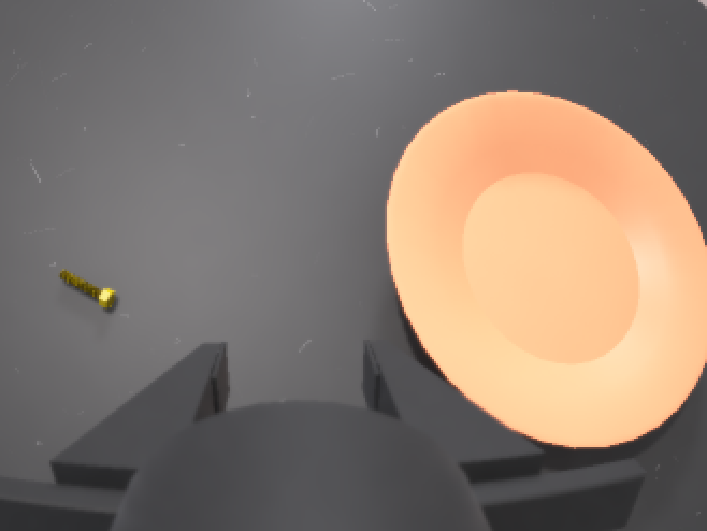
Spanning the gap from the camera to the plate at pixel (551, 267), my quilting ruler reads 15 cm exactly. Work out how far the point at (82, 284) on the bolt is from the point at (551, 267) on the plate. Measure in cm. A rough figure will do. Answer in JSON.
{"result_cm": 14}
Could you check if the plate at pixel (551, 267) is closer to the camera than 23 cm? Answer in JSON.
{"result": true}
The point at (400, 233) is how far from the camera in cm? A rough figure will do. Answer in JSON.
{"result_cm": 13}
